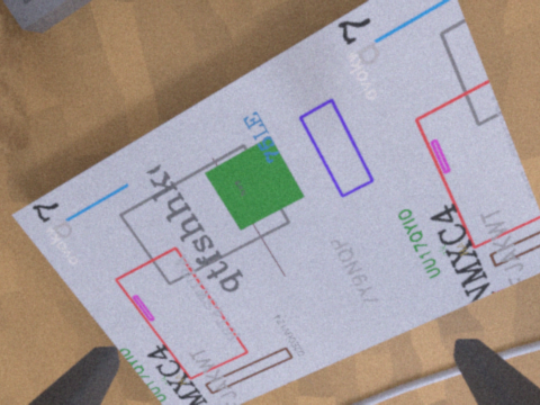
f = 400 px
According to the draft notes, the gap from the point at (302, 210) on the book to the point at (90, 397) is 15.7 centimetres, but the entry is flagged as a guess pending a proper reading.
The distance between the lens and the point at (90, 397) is 10.3 centimetres.
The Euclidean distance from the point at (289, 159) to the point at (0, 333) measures 20.3 centimetres.
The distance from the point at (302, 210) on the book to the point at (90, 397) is 11.6 centimetres.
